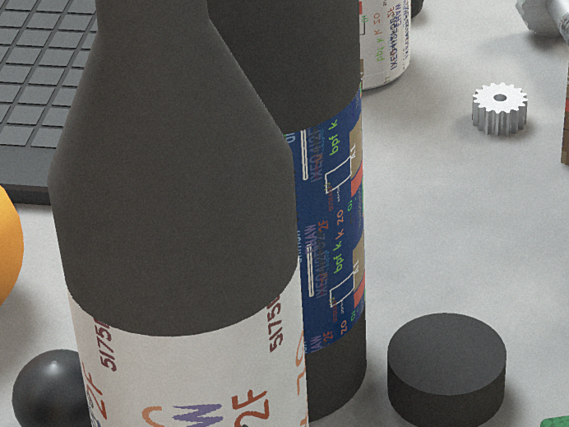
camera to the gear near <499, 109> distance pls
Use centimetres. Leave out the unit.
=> 78.2
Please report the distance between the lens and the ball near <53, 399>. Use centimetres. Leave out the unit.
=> 60.5
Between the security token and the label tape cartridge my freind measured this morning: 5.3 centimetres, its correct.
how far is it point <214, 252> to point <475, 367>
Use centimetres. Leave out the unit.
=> 21.3
